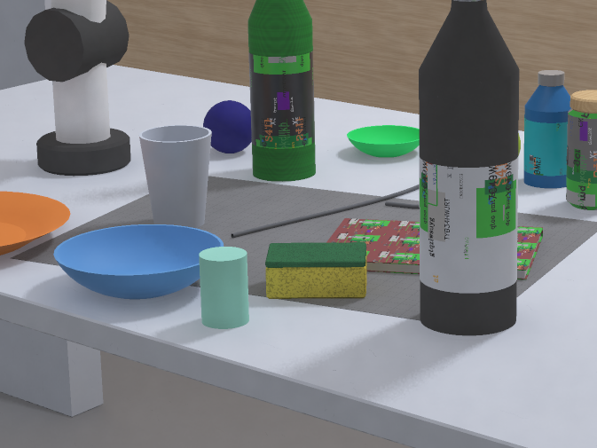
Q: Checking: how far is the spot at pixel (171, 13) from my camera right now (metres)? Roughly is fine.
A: 5.5
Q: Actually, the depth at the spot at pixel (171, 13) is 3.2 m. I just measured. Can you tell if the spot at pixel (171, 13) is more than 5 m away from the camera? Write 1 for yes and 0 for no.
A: 0
